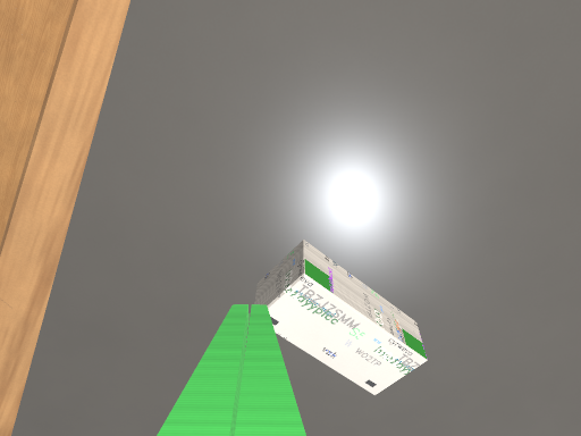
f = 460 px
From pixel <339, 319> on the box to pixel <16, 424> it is 22 centimeters.
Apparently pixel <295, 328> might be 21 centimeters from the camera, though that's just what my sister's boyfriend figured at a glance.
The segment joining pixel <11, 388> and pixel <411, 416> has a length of 23 centimeters.
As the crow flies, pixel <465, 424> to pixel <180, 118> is 23.4 centimeters.
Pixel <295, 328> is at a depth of 19.9 centimeters.
